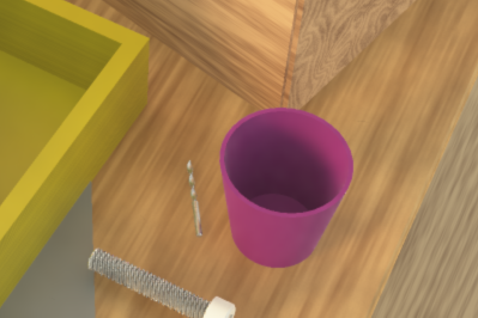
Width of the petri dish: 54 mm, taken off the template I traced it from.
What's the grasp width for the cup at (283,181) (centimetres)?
8.1
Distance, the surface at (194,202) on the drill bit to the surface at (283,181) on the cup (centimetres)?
6.3
